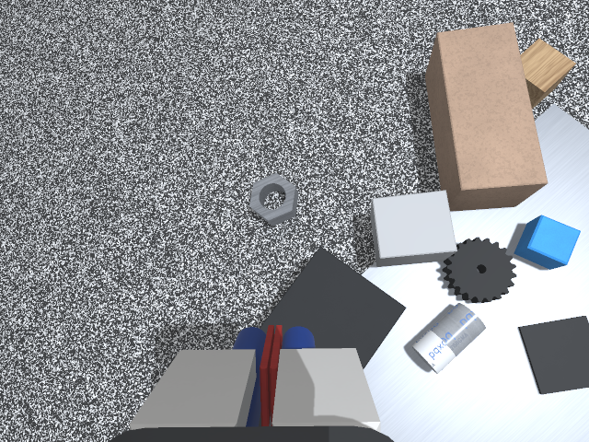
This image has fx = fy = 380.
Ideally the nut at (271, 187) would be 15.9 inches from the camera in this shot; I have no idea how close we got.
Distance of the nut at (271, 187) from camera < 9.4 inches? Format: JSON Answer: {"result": false}
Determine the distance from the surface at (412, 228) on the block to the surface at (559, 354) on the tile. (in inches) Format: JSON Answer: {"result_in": 5.7}
